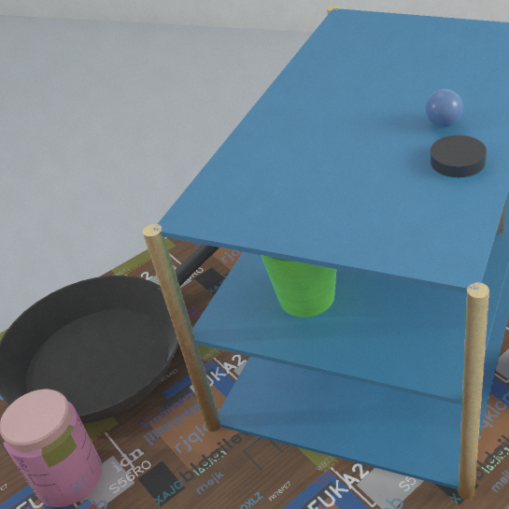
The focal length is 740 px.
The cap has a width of 2.1 inches.
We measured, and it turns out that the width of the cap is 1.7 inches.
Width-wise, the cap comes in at 1.7 inches.
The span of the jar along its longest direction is 4.2 inches.
